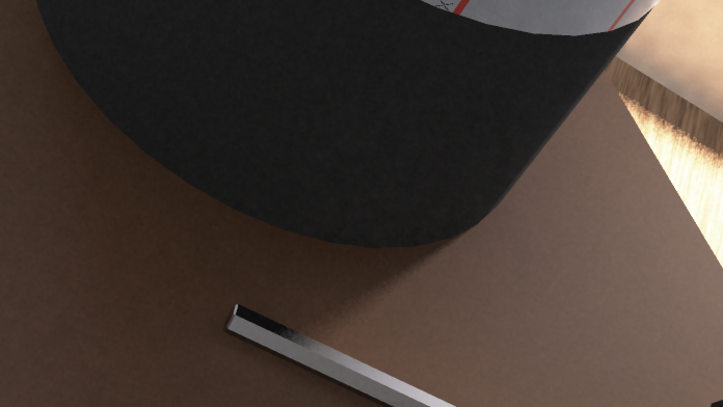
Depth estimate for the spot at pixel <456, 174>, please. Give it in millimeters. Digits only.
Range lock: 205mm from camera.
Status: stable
205

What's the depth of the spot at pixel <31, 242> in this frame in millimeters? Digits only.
186

